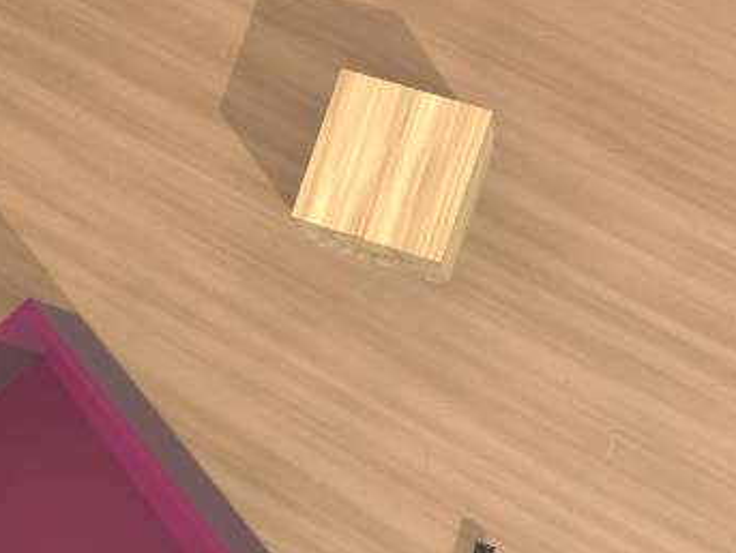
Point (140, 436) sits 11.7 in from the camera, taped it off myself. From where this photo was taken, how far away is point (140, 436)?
11.7 in
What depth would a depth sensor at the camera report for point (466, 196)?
11.8 in
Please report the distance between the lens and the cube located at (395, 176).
11.6 in
